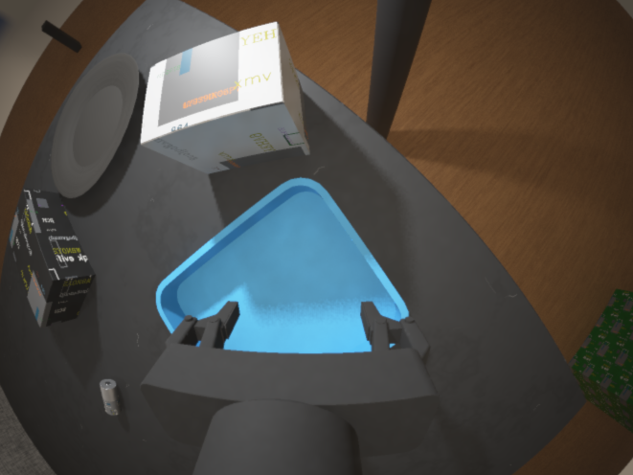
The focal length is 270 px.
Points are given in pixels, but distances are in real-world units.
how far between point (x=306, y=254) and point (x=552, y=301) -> My estimate is 1394 millimeters.
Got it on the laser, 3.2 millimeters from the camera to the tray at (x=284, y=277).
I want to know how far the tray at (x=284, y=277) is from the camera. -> I think there's been a mix-up: it looks like 229 millimeters, not 3.2 millimeters.
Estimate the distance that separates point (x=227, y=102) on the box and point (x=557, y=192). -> Straight line: 1479 millimeters.
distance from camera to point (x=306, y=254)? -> 227 millimeters.
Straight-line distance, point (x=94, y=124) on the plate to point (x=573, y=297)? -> Close to 1835 millimeters.
